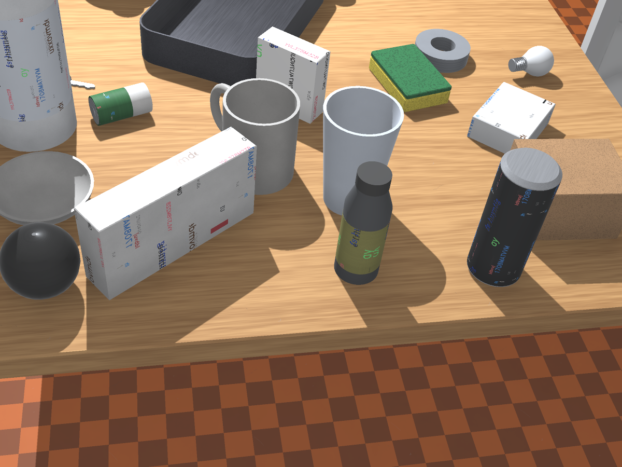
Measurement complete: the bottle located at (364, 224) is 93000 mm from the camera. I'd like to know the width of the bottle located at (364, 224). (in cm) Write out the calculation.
93000 mm can't be right, so I'll go by the picture.
Distance ≈ 69.6 cm
Edges: (341, 219), (388, 227)
Size in the image = √((388 - 341)² + (227 - 219)²) = 48 px
Focal length ≈ 800 px
True size = distance × size in the image / focal length = 69.6 × 48 / 800 = 4.2 cm
